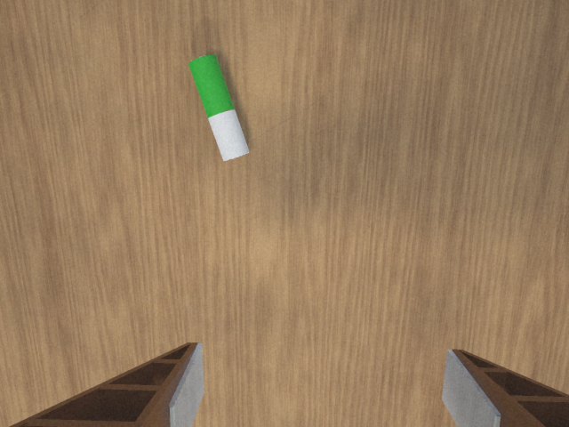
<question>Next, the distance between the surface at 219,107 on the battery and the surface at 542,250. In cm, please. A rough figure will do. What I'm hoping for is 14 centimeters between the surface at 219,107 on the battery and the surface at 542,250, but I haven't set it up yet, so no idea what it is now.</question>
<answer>20</answer>
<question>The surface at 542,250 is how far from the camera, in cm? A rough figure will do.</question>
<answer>21</answer>
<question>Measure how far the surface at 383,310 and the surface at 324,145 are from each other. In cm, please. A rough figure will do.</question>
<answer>10</answer>
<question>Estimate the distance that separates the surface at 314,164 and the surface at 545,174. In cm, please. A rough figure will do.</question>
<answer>13</answer>
